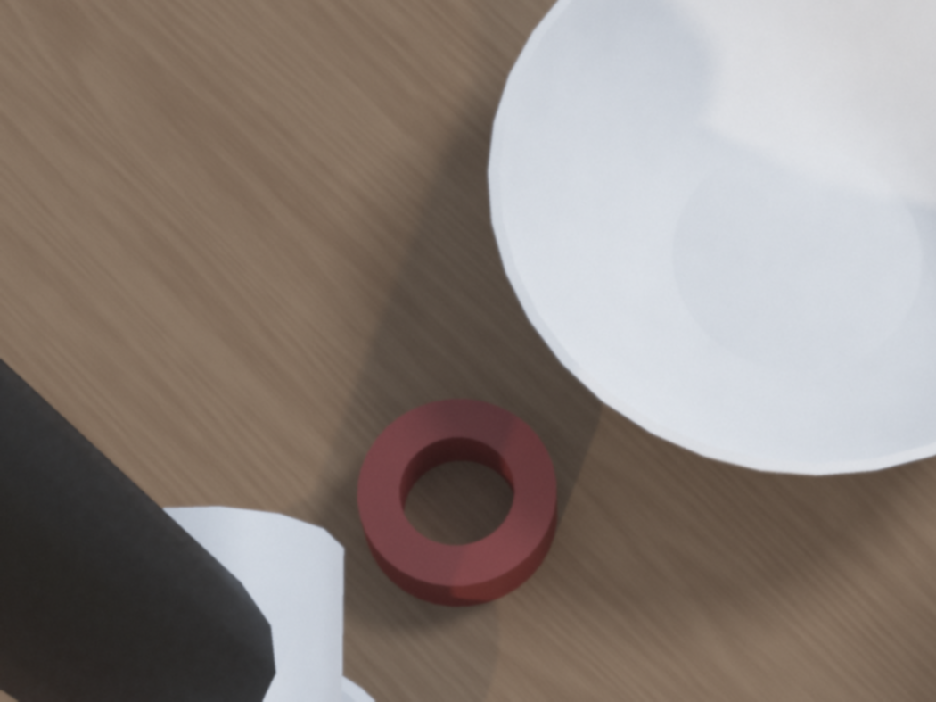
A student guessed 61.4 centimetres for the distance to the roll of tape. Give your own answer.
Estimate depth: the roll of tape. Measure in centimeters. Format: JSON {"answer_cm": 75.9}
